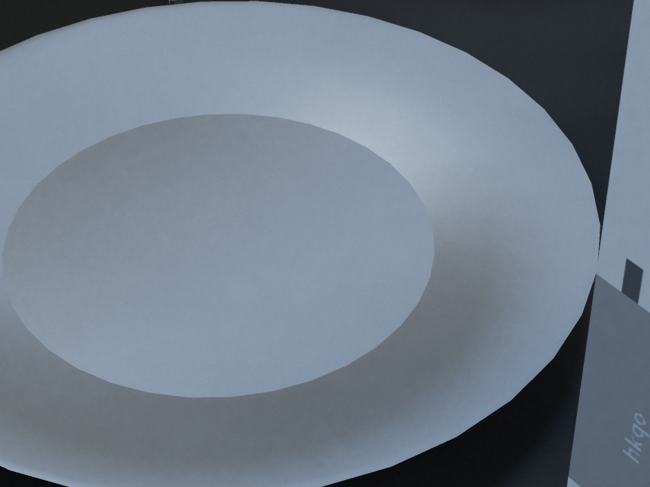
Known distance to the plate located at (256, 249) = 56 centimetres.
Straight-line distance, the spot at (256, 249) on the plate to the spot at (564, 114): 13.9 centimetres.
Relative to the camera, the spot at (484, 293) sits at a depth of 53.3 centimetres.
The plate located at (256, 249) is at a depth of 56 centimetres.
